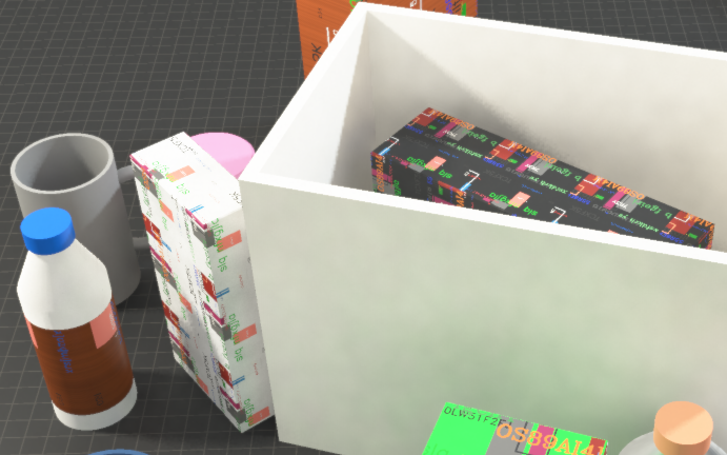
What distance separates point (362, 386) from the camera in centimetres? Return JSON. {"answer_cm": 81}
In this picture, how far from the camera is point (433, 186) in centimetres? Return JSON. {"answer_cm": 82}
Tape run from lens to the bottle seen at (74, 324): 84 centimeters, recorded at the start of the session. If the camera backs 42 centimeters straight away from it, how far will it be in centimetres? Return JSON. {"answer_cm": 126}
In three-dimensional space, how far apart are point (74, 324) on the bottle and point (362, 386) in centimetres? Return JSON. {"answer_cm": 19}
